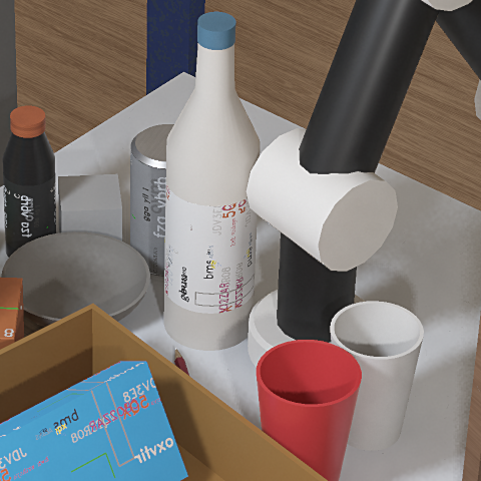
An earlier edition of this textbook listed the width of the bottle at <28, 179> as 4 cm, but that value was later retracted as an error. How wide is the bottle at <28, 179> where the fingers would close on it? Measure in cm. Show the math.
Depth ≈ 216.4 cm
Edge pixels: (3, 182), (54, 180)
Size in the image = √((54 - 3)² + (182 - 180)²) = 51 px
Focal length ≈ 2510 px
Real size = depth × size in the image / focal length = 216.4 × 51 / 2510 = 4.4 cm
